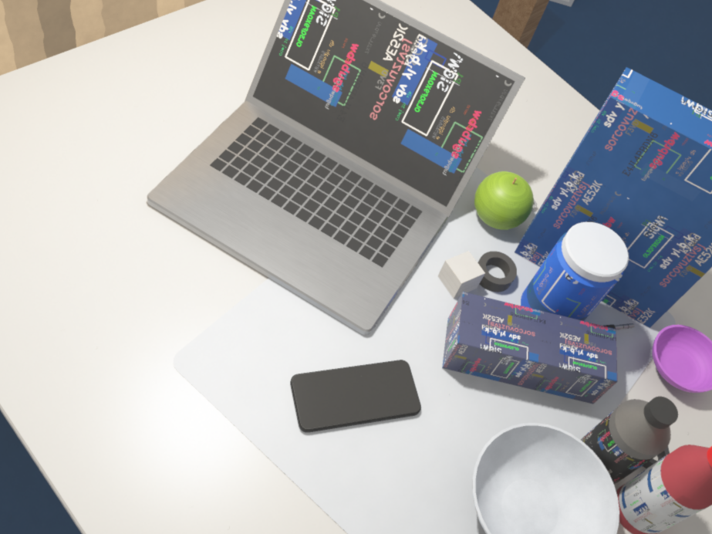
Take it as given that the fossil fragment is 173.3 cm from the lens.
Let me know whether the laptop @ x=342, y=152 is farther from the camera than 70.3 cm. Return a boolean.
true
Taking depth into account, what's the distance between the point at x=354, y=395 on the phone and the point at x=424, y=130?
36.5 cm
